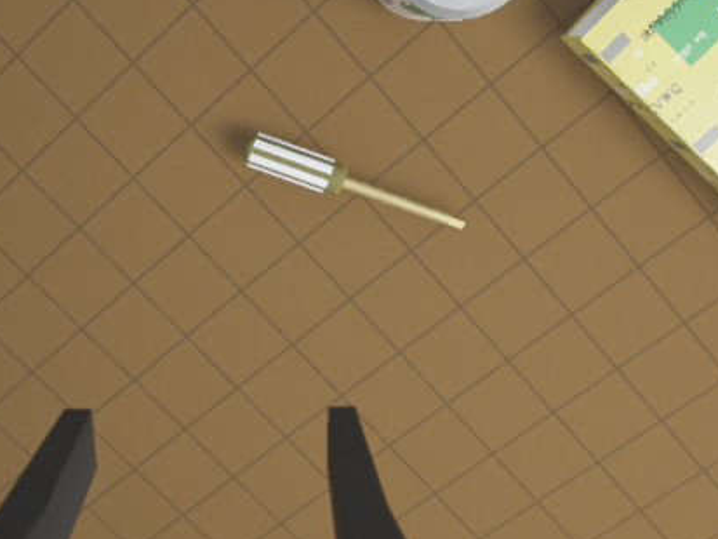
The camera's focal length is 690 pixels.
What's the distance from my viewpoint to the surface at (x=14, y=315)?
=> 461 millimetres.
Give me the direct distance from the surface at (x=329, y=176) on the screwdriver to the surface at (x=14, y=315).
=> 242 millimetres.
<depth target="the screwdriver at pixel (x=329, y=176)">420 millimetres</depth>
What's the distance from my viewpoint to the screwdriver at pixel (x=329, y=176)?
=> 420 millimetres.
